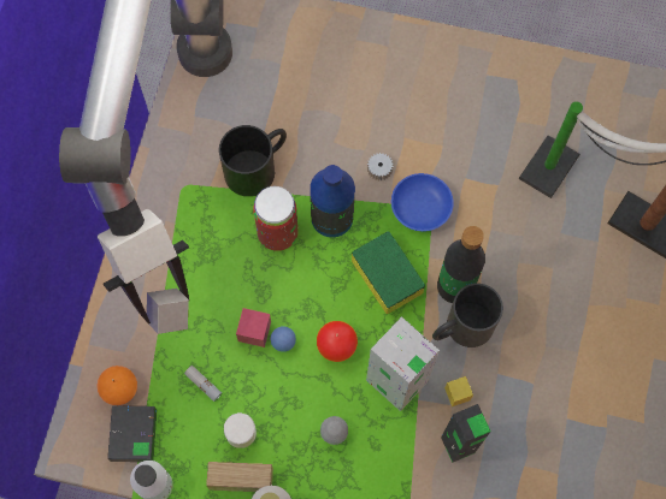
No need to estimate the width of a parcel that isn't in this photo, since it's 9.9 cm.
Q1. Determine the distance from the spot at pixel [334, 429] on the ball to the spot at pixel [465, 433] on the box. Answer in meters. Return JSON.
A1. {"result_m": 0.23}

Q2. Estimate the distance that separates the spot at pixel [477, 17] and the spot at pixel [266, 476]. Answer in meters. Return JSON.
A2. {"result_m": 1.72}

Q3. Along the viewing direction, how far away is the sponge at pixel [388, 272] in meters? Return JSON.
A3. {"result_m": 1.78}

